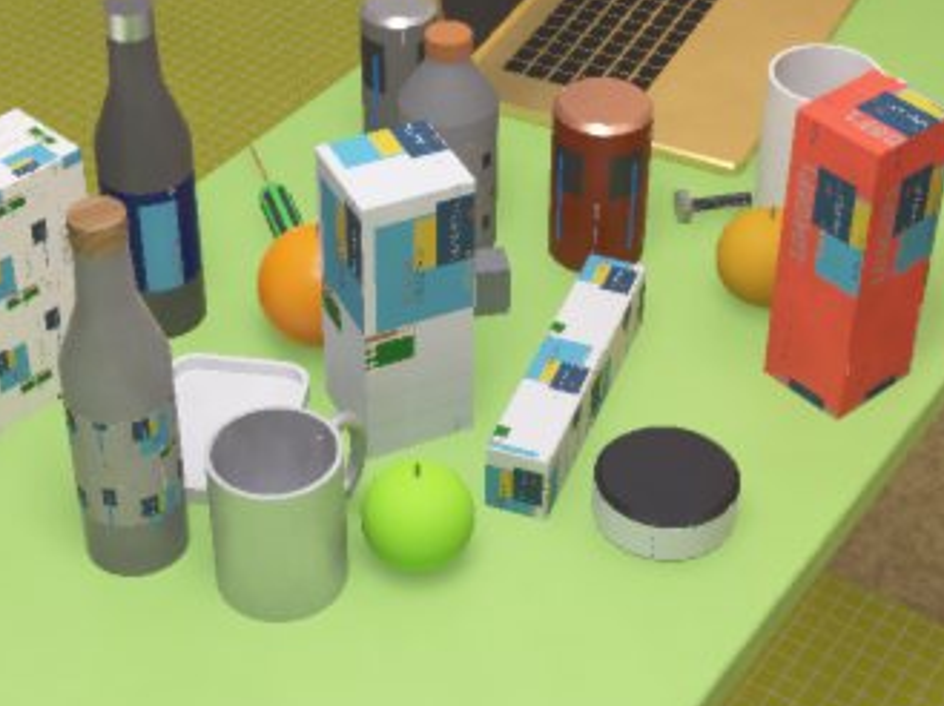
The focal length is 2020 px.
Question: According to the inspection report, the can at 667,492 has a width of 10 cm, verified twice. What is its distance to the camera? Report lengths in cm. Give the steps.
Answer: Actual span ≈ 10.0 cm (given)
Edges: (592, 493), (738, 493)
Span in the image = 738 − 592 = 146 px
Depth = focal length × actual span ÷ span in the image = 2020 × 10.0 ÷ 146 = 138.4 cm
